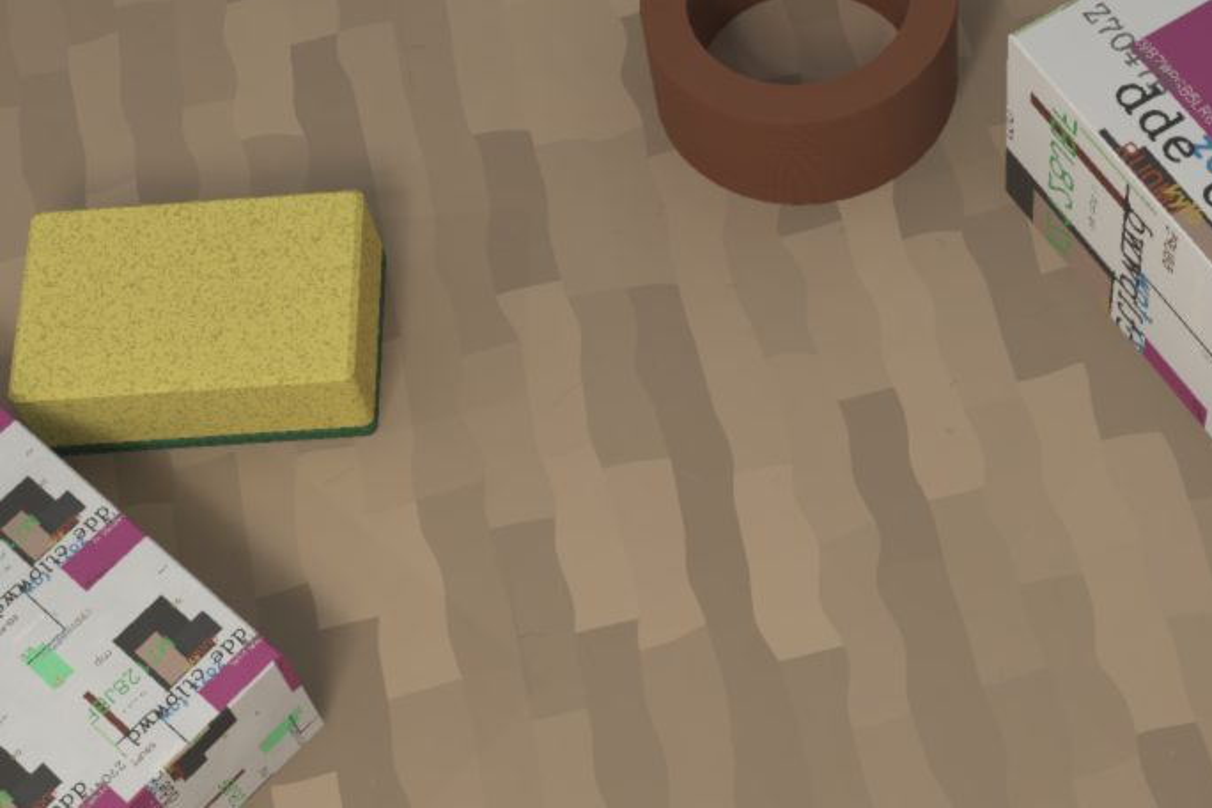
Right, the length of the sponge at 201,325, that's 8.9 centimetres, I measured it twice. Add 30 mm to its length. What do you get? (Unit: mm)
119 mm.
